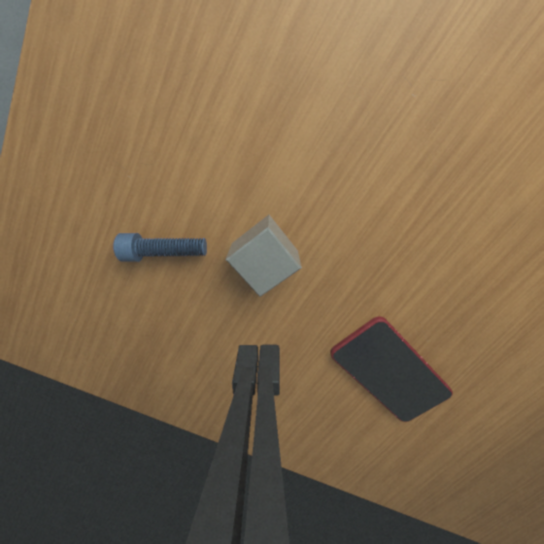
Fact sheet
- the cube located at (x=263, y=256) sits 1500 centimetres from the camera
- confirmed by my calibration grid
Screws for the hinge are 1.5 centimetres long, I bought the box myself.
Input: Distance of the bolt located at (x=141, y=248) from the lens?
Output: 24.9 centimetres
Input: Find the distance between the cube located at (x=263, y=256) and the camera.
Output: That 1500 centimetres doesn't fit this picture. I'd estimate 22.8 centimetres.
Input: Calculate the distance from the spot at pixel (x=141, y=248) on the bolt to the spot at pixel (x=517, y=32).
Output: 31.5 centimetres
